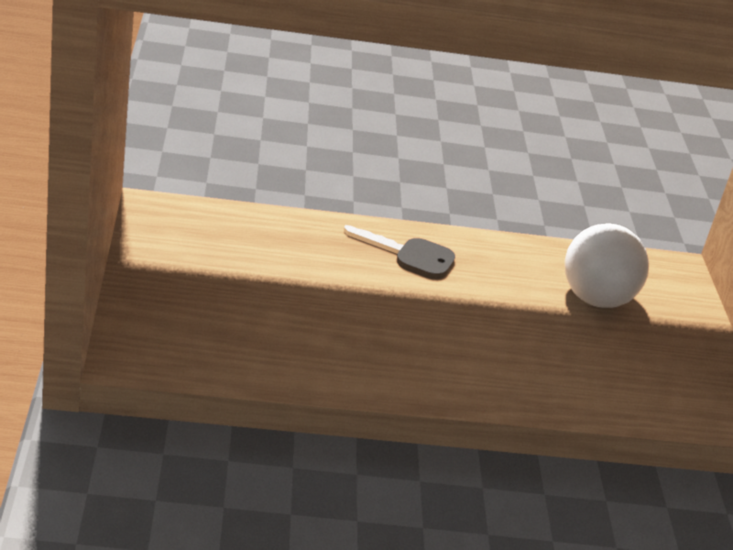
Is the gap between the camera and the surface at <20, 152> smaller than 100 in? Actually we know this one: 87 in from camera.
Yes.
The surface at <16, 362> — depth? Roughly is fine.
About 70 in.
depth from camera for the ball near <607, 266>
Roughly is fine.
About 25 in.
